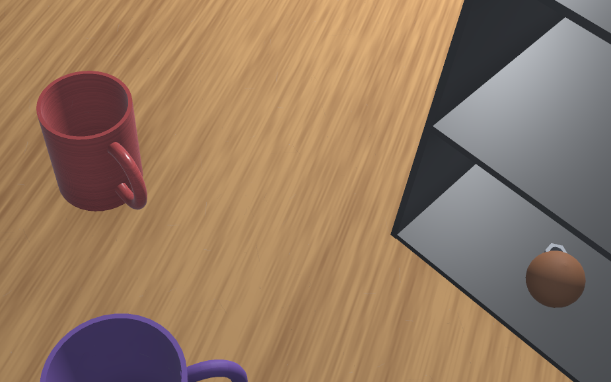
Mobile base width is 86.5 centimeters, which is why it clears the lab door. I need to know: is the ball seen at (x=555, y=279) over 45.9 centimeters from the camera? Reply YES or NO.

YES

